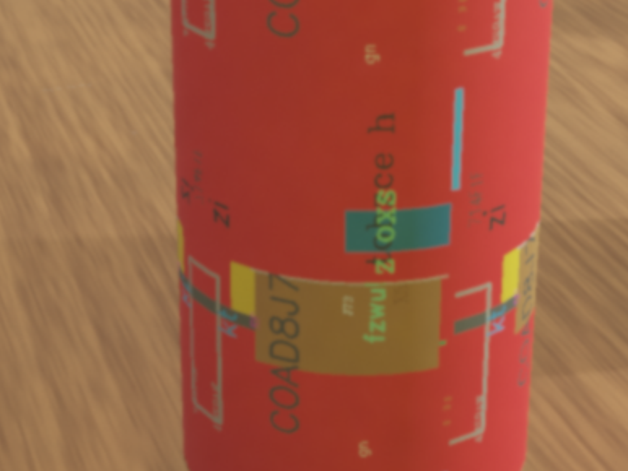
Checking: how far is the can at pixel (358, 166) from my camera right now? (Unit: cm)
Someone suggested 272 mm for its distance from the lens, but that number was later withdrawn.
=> Looks like 29 centimetres.
